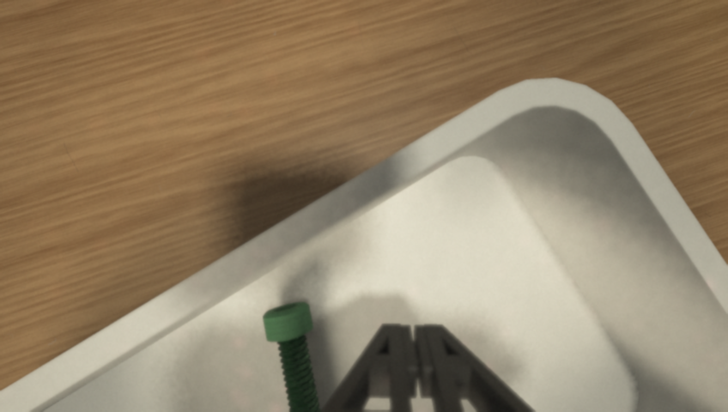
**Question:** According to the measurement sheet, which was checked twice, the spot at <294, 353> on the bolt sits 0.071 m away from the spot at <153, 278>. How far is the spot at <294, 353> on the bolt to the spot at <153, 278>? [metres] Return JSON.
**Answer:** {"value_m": 0.071}

